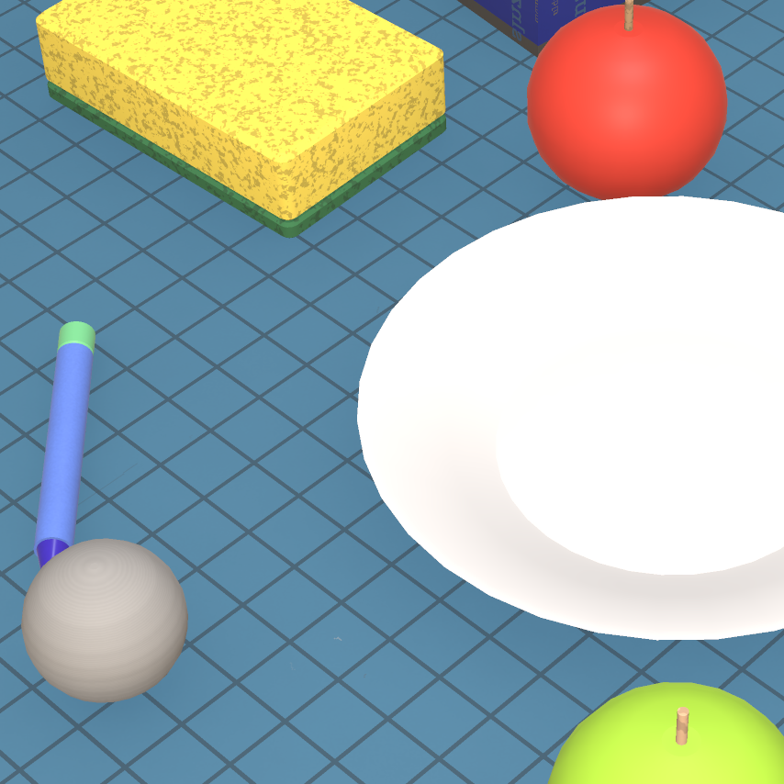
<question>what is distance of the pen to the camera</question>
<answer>65.3 centimeters</answer>
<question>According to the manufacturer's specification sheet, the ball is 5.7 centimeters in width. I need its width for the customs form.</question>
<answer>5.7 centimeters</answer>
